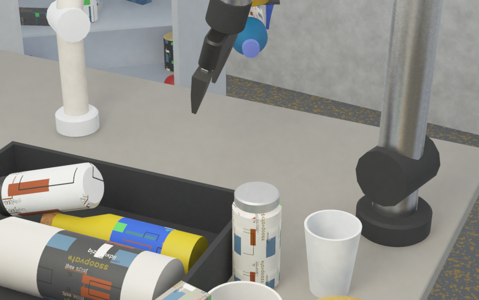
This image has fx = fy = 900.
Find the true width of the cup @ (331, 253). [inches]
Approximately 2.4 inches.

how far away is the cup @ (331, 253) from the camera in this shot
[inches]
Approximately 42.9 inches.

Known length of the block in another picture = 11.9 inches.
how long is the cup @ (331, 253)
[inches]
Approximately 4.2 inches.

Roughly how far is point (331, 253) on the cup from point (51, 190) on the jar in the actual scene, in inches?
Approximately 14.7 inches.

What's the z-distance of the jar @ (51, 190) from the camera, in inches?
Approximately 46 inches.

